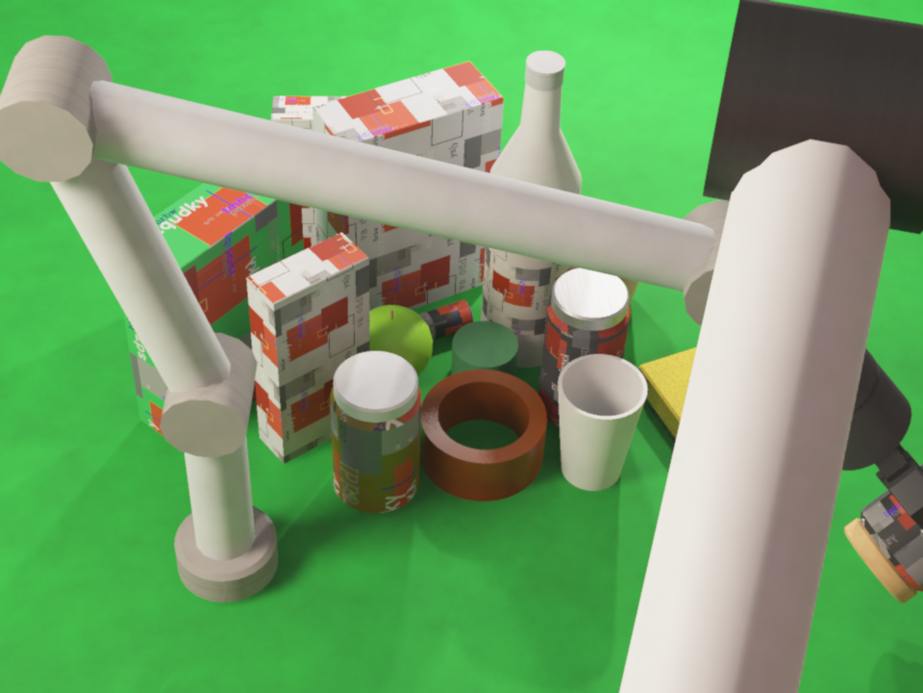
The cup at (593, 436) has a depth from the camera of 127.3 centimetres.
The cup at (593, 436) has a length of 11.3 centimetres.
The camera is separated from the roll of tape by 136.5 centimetres.
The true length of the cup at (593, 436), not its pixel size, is 11.3 centimetres.
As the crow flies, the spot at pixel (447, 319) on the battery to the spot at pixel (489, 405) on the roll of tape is 10.7 centimetres.
